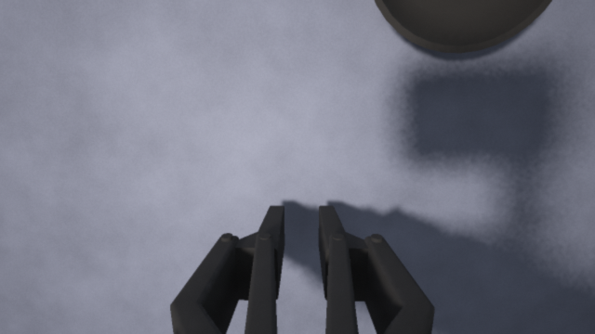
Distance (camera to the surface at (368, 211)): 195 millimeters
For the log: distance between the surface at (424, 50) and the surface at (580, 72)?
93 millimeters
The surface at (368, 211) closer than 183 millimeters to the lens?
no
